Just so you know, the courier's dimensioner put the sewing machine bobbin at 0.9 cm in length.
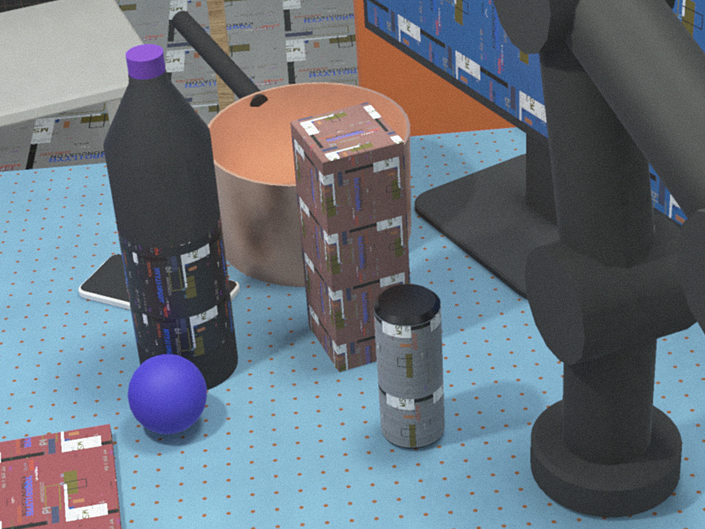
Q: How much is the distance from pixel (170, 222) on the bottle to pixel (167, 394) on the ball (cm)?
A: 14.2
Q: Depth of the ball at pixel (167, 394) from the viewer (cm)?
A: 126.8
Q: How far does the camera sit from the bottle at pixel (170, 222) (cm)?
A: 125.1
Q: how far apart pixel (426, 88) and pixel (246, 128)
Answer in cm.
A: 129.5
